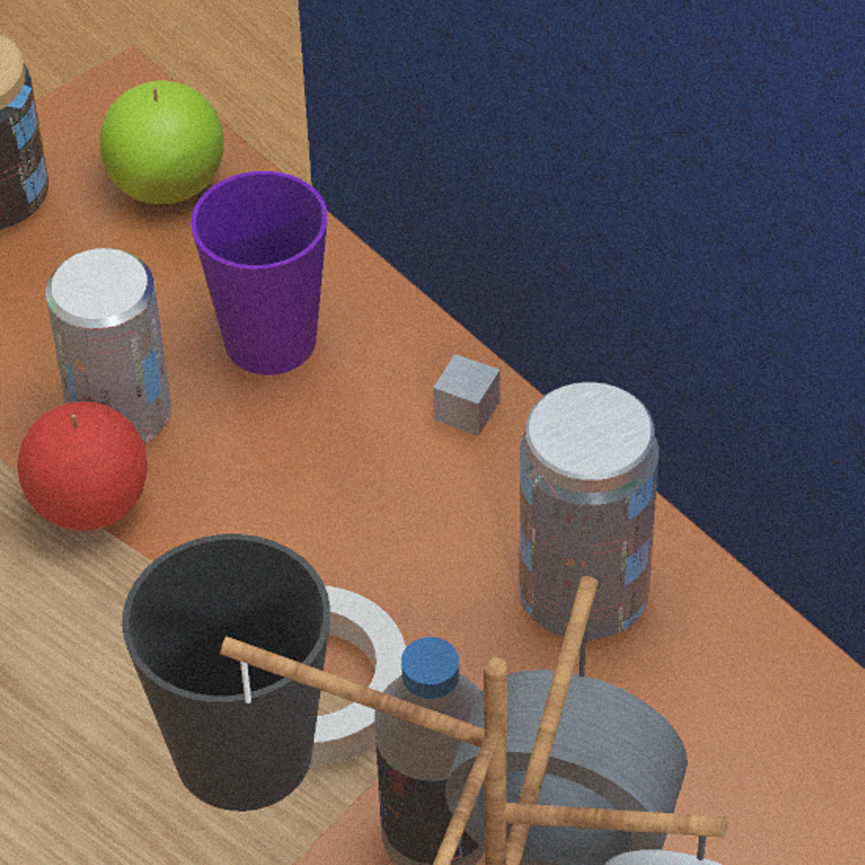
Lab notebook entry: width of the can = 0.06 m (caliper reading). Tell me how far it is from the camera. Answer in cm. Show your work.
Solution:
Real span = 6.0 cm (given)
Endpoints: (57, 355), (161, 340)
Apparent span = √((161 - 57)² + (355 - 340)²) = 105 px
Focal length ≈ 2820 px
Depth = focal length × real span / apparent span = 2820 × 6.0 / 105 = 161.1 cm
